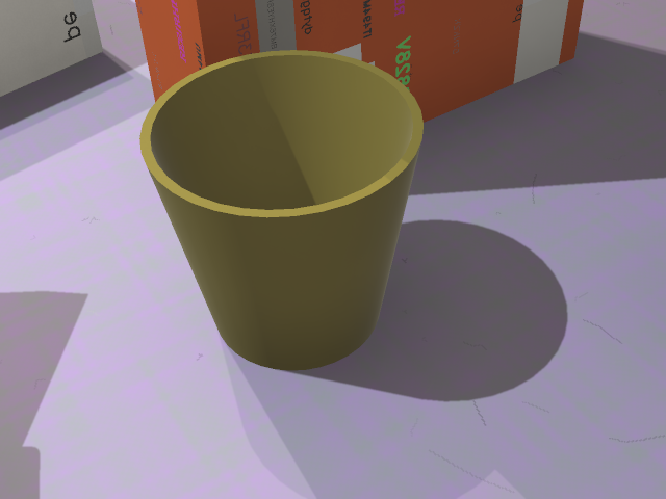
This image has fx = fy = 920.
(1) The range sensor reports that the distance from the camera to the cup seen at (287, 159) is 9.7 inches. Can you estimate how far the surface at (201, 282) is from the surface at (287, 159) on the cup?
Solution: 1.8 inches
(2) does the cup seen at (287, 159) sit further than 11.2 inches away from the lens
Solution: no
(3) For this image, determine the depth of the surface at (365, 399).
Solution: 8.9 inches
